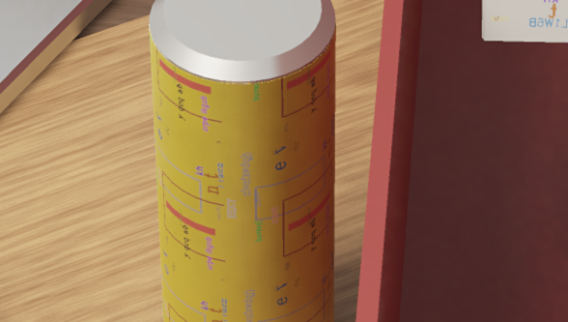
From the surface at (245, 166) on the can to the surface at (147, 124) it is 0.16 meters.
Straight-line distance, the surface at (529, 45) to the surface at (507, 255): 0.1 meters.
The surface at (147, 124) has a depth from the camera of 1.01 meters.
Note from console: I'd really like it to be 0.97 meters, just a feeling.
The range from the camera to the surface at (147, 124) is 1.01 meters.
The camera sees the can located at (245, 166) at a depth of 0.86 meters.
